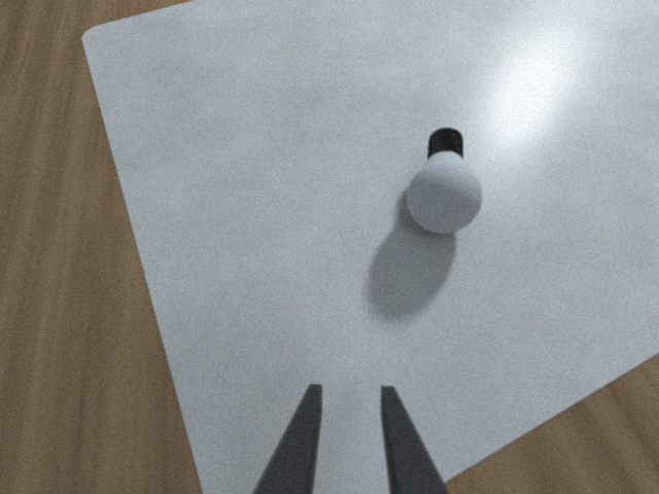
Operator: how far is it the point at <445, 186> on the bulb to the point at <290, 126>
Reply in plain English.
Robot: Straight-line distance, the point at <445, 186> on the bulb to the point at <290, 126>: 87 mm.
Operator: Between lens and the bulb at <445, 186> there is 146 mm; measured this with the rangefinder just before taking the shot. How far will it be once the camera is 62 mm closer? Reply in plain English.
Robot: Going by the figure you gave, it's 84 mm.
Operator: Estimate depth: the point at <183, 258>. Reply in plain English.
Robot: The point at <183, 258> is at a depth of 165 mm.
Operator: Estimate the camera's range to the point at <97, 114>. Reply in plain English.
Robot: Relative to the camera, the point at <97, 114> sits at a depth of 214 mm.
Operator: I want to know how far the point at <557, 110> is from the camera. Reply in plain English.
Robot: The distance between the lens and the point at <557, 110> is 207 mm.
